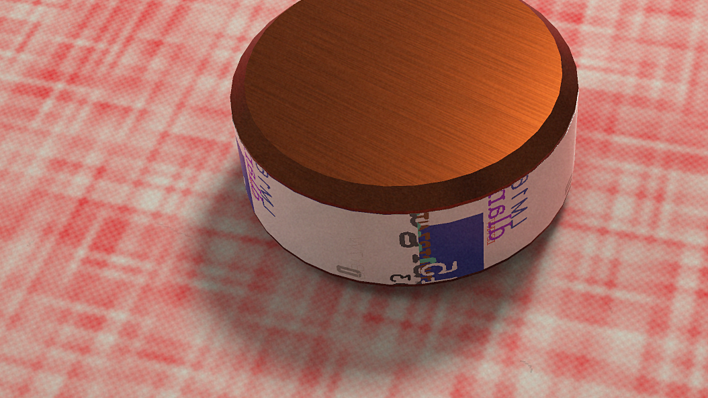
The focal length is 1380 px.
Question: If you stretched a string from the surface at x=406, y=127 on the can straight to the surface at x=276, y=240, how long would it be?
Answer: 0.046m

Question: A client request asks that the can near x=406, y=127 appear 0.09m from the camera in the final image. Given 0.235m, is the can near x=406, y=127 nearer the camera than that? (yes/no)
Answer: no

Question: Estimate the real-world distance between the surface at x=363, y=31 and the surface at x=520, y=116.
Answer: 0.049m

